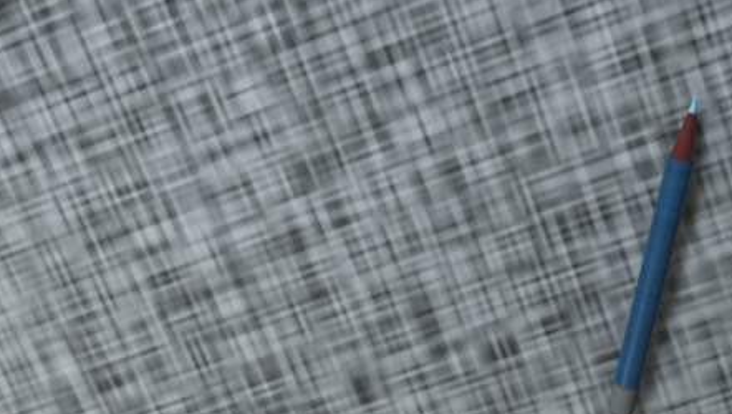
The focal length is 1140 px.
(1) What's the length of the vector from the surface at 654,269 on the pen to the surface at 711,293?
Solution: 2.7 centimeters
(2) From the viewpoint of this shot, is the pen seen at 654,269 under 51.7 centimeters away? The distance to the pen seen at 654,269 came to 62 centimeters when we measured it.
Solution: no
